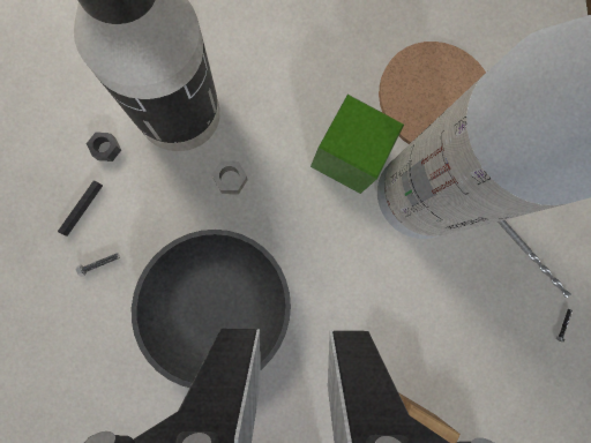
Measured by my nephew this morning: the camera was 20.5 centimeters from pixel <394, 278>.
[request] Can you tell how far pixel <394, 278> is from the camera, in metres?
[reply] 0.205 m
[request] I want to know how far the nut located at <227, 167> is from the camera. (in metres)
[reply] roughly 0.201 m
